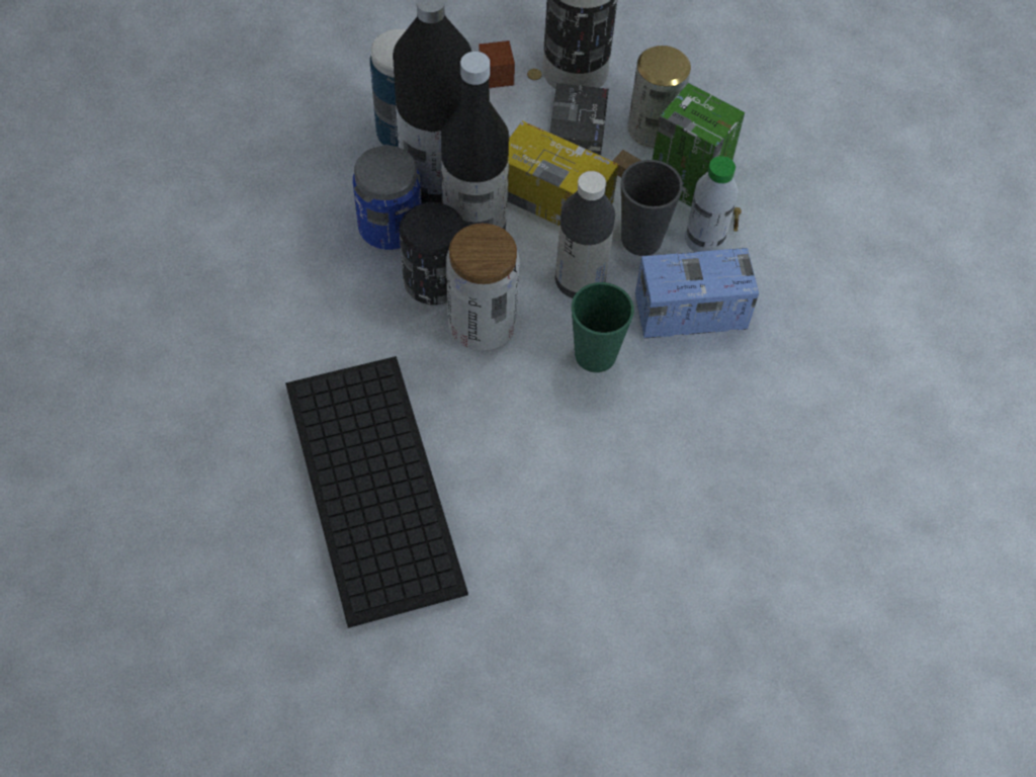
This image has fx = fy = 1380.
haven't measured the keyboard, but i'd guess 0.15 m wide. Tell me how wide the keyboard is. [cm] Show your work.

Depth ≈ 150.0 cm
Endpoints: (317, 505), (432, 474)
Size in pixels = sqrt((432 - 317)^2 + (505 - 474)^2) = 119 px
Actual size = depth * size in pixels / focal length = 150.0 * 119 / 1380 = 12.9 cm
